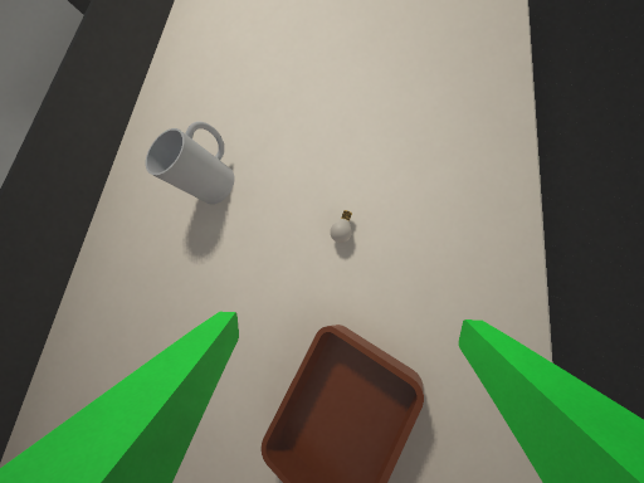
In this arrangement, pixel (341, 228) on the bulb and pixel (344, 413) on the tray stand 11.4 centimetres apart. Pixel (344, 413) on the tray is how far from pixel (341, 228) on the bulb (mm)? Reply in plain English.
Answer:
The Euclidean distance from pixel (341, 228) on the bulb to pixel (344, 413) on the tray measures 114 mm.
